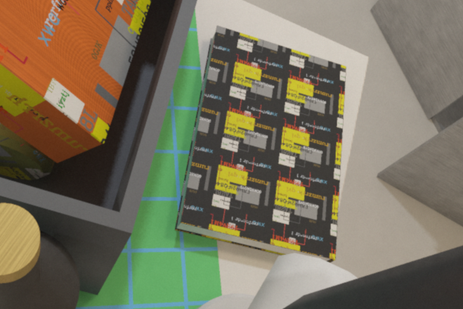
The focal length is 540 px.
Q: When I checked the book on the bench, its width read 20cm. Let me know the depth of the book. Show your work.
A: True span = 20.0 cm, as given
Endpoints: (193, 129), (341, 157)
Apparent span = sqrt((341 - 193)^2 + (157 - 129)^2) = 151 px
Depth = focal length * true span / apparent span = 540 * 20.0 / 151 = 71.5 cm
